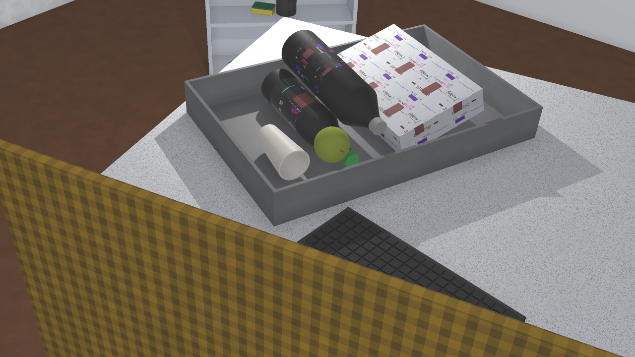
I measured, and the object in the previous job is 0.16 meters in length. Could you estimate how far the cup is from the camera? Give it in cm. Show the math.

Physical span ≈ 11.9 cm
Endpoints: (259, 130), (303, 173)
Span in pixels = √((303 - 259)² + (173 - 130)²) = 62 px
Focal length ≈ 740 px
Depth = focal length × physical span / span in pixels = 740 × 11.9 / 62 = 142.0 cm
